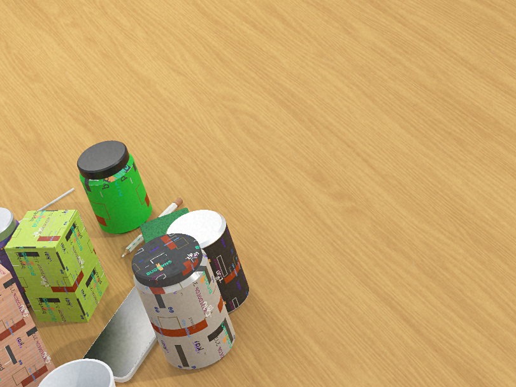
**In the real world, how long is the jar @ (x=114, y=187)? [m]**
0.12

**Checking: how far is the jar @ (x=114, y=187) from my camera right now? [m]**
1.88

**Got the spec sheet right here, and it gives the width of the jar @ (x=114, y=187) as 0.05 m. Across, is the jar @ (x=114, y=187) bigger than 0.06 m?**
no

